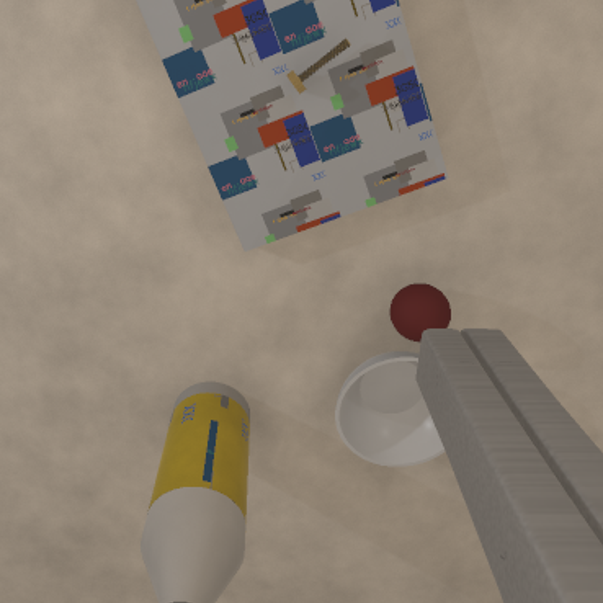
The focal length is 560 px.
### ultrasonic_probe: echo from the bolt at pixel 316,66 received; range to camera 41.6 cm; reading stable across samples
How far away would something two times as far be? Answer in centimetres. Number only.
83.2

